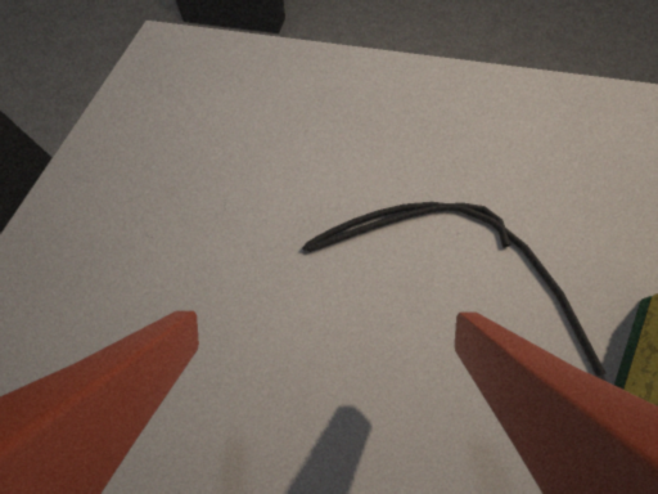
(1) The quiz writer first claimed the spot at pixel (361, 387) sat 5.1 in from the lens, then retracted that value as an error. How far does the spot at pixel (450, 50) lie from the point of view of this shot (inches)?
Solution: Depth: 61 in.
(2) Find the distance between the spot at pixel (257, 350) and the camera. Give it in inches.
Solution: About 6.4 in from the camera.
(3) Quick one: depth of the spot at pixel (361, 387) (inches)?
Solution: Approximately 6.1 in.
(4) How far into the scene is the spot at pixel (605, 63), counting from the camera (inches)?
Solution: Estimated at 59.3 in.
